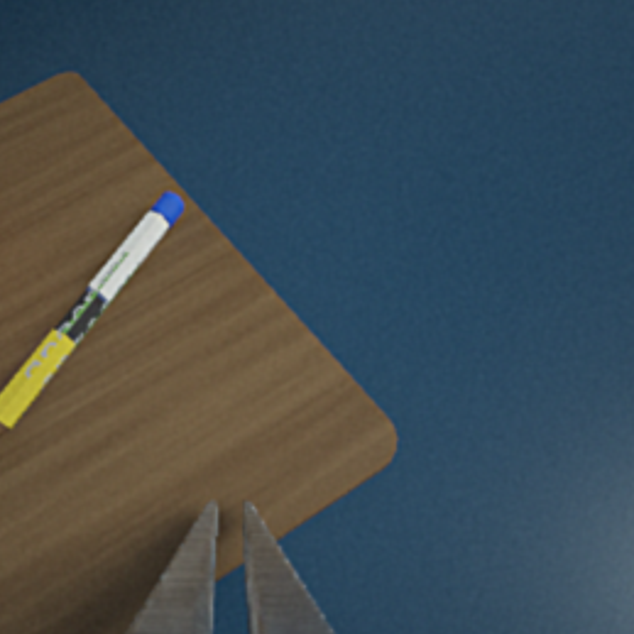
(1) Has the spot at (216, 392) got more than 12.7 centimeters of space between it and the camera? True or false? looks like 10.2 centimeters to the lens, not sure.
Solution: True
